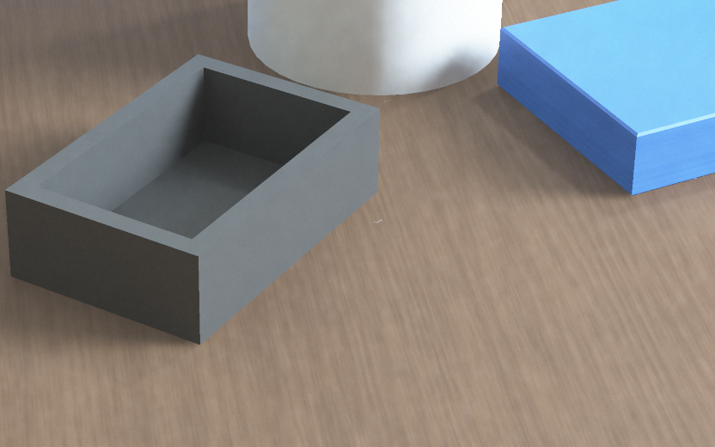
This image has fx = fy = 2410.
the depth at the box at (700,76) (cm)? 77.3 cm
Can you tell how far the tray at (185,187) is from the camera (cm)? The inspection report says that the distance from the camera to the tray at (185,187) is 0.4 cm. About 74.6 cm, going by the photo. Is 0.4 cm a typo?
